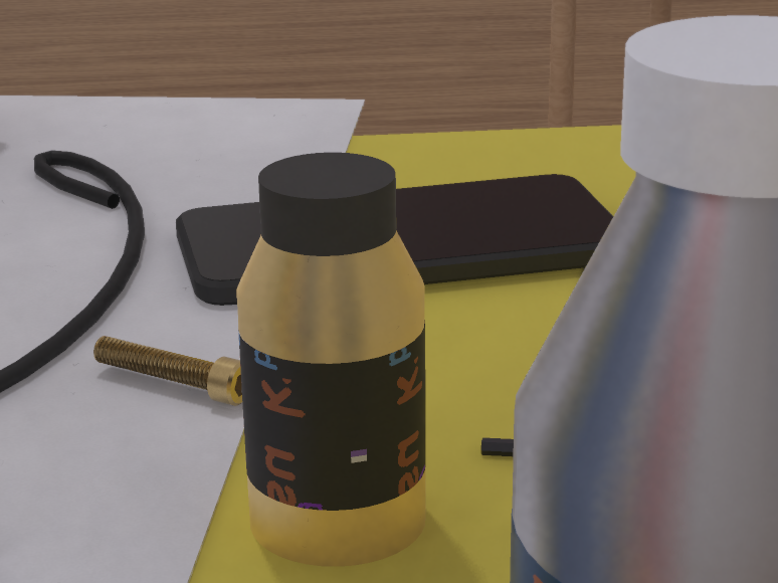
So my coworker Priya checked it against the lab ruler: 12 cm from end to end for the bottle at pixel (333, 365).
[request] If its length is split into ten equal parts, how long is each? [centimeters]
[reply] 1.2 cm
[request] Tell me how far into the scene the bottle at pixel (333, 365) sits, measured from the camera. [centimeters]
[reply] 47 cm
